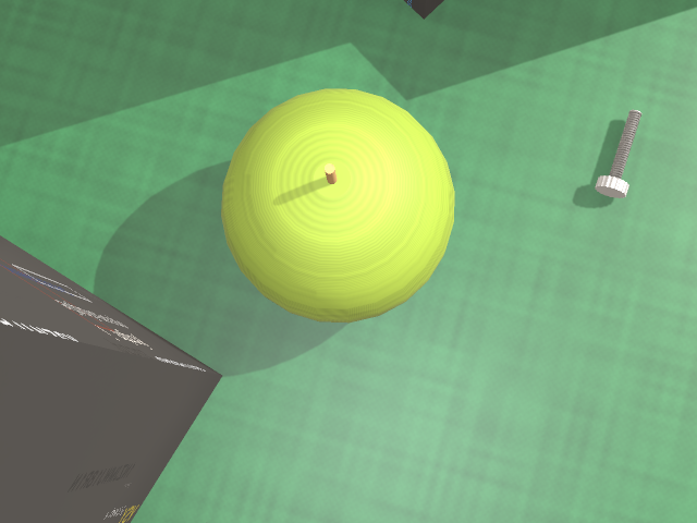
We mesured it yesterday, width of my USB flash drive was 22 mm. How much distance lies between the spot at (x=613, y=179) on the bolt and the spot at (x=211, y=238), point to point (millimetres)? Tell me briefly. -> Straight line: 125 mm.
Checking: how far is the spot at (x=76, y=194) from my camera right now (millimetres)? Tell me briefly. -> The depth is 291 mm.
